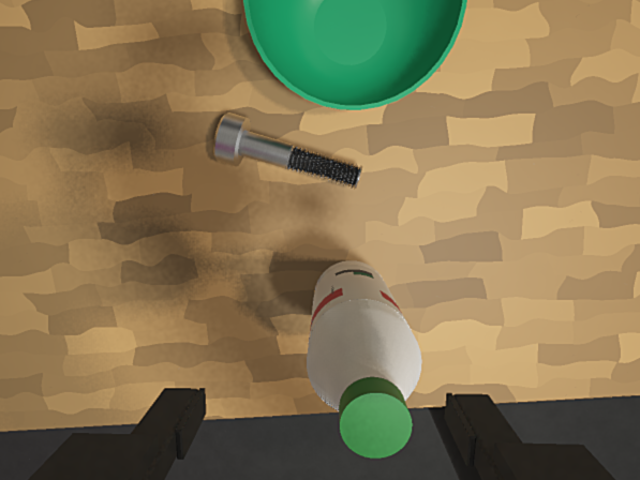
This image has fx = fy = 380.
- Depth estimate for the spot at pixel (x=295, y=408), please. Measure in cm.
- Approx. 35.3 cm
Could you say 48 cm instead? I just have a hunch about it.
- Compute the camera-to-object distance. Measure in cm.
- Approx. 35.3 cm
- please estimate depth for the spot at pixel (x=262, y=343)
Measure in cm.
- Approx. 34.4 cm
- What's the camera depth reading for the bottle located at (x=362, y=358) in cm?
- Approx. 18.3 cm
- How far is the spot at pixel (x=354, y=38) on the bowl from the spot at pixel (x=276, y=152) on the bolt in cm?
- Approx. 10.9 cm
